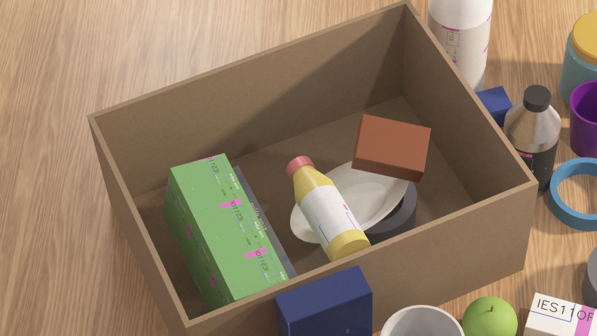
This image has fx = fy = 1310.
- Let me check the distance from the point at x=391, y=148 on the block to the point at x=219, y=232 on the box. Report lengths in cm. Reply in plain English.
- The Euclidean distance from the point at x=391, y=148 on the block to the point at x=219, y=232 on the box measures 21 centimeters.
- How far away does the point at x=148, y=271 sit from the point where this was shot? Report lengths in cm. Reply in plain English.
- The z-distance from the camera to the point at x=148, y=271 is 144 centimeters.
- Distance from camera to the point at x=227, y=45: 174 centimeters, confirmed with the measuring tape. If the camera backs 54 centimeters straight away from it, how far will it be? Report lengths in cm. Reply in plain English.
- That comes to 228 centimeters.
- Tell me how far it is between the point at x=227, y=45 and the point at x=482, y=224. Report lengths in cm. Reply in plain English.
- The distance from the point at x=227, y=45 to the point at x=482, y=224 is 50 centimeters.
